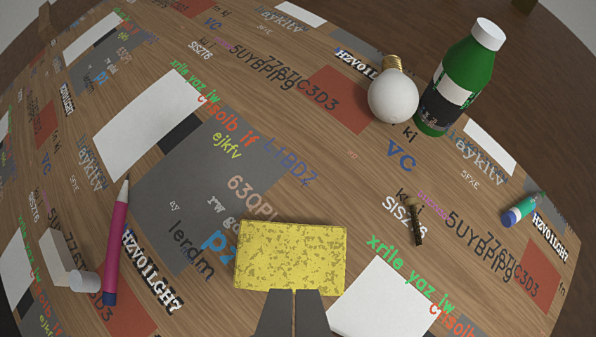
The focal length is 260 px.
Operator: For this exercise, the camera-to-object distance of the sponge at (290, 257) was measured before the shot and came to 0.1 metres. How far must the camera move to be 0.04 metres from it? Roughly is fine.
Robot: That comes to 0.06 metres.
